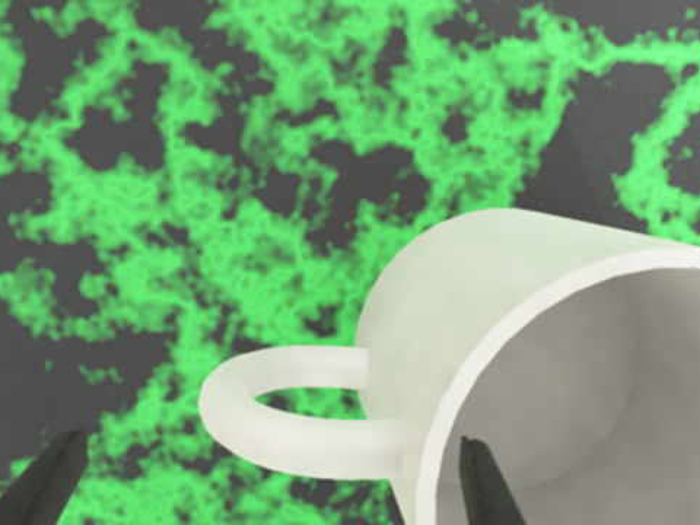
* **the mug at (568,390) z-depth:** 22.7 centimeters
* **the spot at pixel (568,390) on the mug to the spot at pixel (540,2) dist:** 10.4 centimeters
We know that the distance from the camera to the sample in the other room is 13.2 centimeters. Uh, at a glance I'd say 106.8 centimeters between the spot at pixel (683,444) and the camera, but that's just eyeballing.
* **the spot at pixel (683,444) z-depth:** 19.7 centimeters
